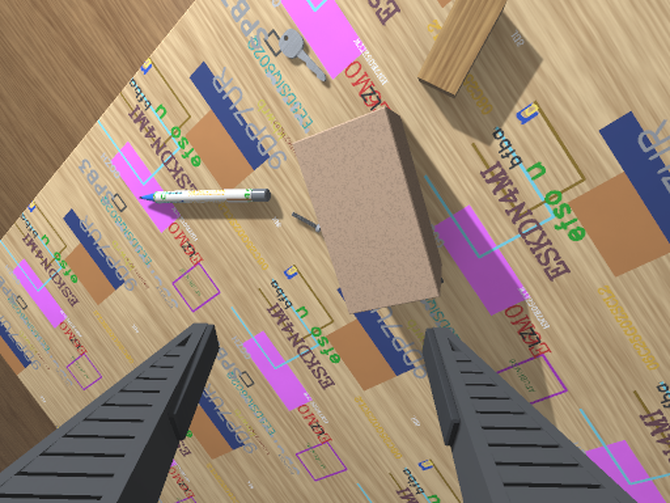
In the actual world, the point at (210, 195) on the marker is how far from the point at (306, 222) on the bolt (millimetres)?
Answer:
95
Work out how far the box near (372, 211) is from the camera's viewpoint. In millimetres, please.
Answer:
233
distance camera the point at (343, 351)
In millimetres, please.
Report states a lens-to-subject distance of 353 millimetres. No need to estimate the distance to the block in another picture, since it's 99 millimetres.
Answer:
353
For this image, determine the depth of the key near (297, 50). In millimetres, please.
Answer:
289
